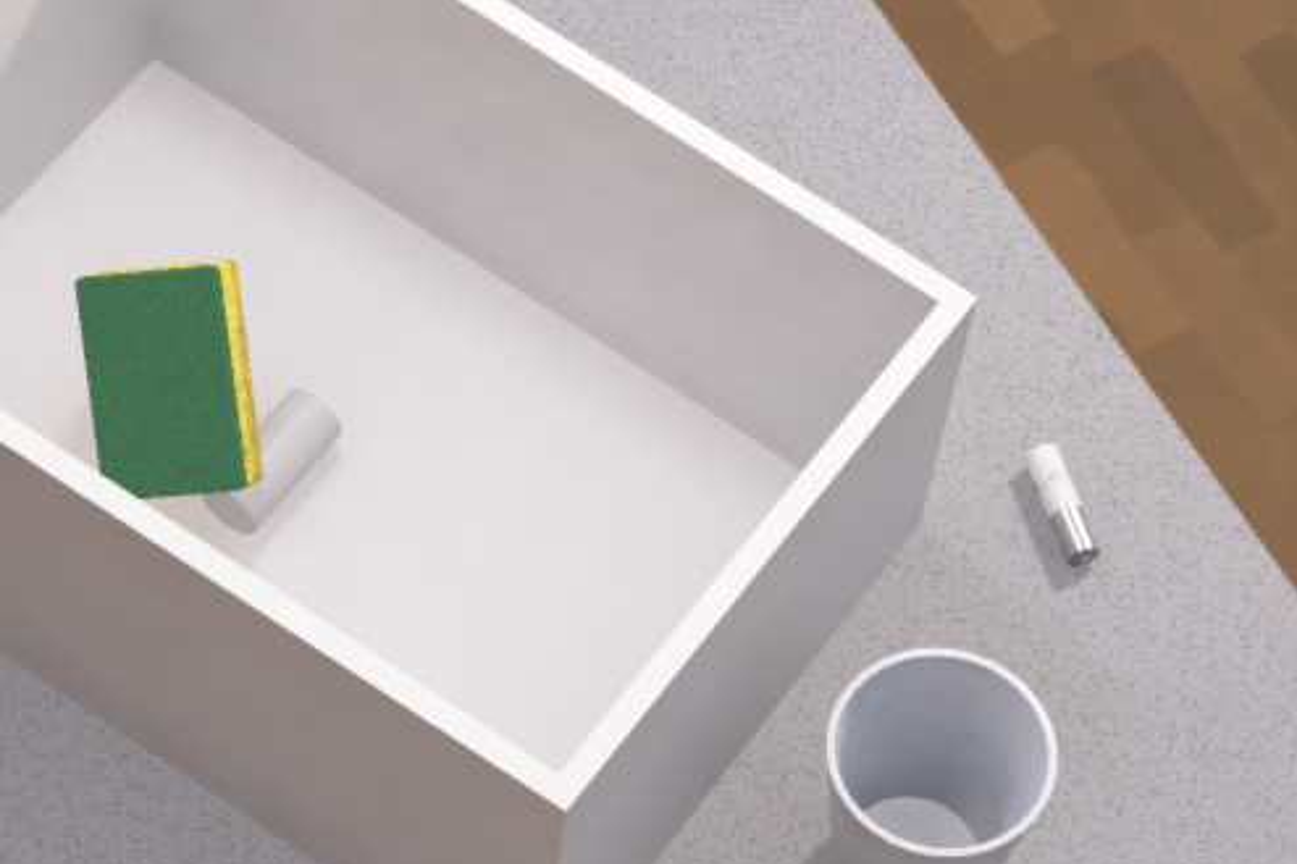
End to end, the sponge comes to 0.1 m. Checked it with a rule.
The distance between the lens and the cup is 2.04 m.
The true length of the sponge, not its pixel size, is 0.1 m.
